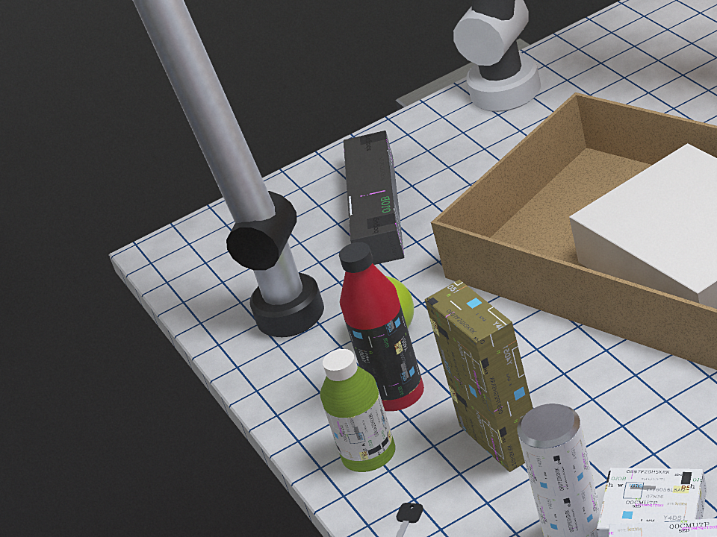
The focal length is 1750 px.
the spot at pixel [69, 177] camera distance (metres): 4.11
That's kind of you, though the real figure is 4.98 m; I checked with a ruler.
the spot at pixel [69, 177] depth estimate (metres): 4.98
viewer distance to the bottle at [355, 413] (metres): 1.96
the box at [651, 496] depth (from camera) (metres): 1.83
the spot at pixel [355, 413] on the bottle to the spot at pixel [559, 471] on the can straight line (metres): 0.29
